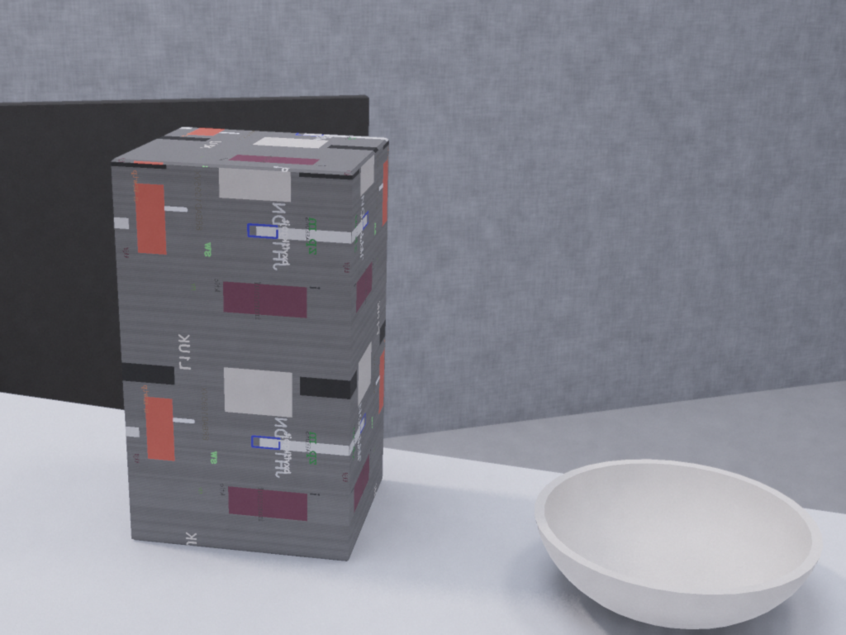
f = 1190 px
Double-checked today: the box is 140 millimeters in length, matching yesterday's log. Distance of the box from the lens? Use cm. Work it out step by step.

Physical size ~ 14.0 cm (as stated)
Endpoints: (242, 549), (250, 130)
Size in the image = sqrt((250 - 242)**2 + (549 - 130)**2) = 419 px
Depth = focal length * physical size / size in the image = 1190 * 14.0 / 419 = 39.8 cm
